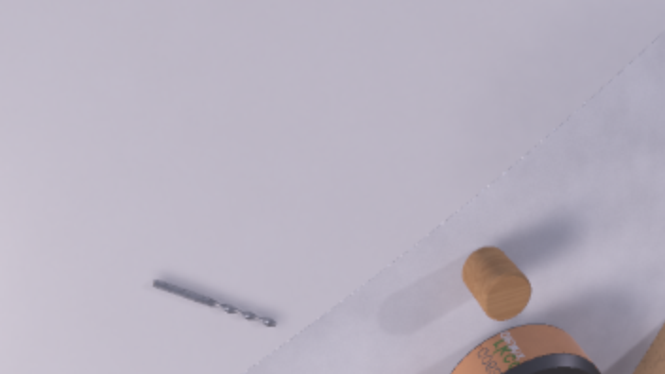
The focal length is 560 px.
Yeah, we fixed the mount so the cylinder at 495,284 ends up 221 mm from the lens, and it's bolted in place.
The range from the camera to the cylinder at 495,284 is 221 mm.
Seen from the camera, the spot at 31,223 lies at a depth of 215 mm.
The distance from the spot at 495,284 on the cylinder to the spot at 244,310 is 109 mm.
